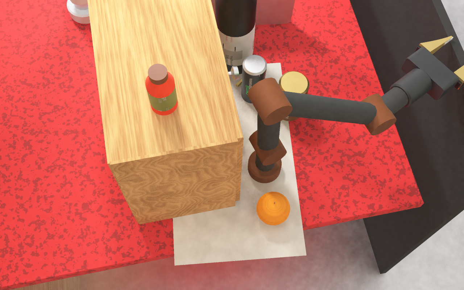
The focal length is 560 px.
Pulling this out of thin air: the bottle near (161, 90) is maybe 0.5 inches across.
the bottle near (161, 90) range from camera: 34.2 inches
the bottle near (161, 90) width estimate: 1.8 inches
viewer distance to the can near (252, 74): 47.6 inches
